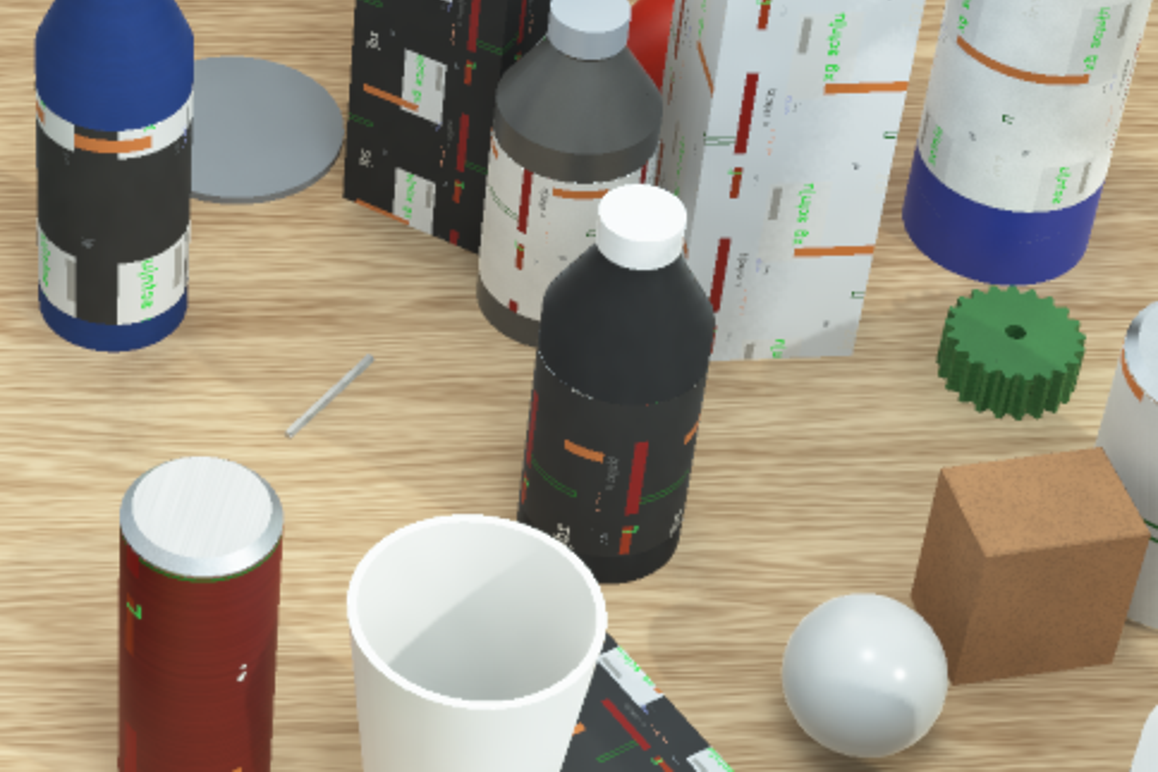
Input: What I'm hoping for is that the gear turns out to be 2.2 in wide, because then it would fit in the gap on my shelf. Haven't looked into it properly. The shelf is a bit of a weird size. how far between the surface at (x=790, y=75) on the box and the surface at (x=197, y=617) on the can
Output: 12.7 in.
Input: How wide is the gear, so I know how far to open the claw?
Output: 2 in.
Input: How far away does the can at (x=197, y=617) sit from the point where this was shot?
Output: 42.5 in.
